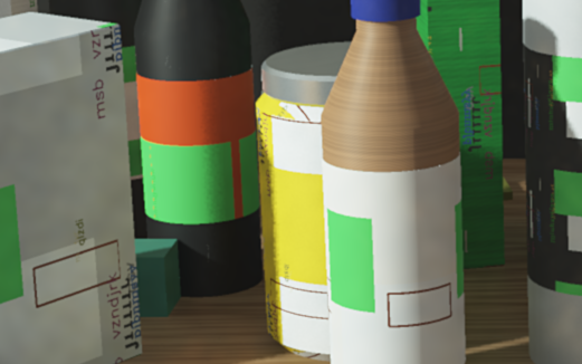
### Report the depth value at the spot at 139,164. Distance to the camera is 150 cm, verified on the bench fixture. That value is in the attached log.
150 cm

